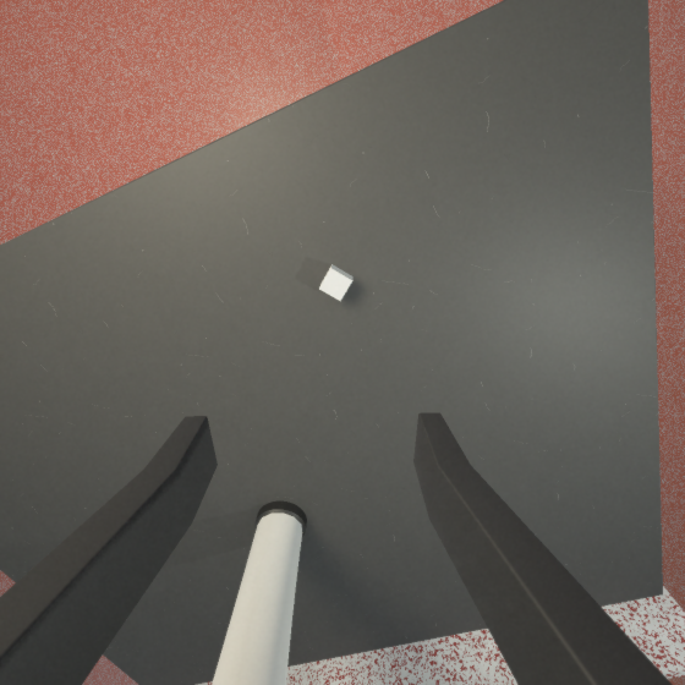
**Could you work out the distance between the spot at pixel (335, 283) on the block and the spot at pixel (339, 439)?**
26cm

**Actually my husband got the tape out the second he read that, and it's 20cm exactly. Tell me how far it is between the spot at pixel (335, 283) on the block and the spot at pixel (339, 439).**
20cm

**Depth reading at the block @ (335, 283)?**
31.2cm

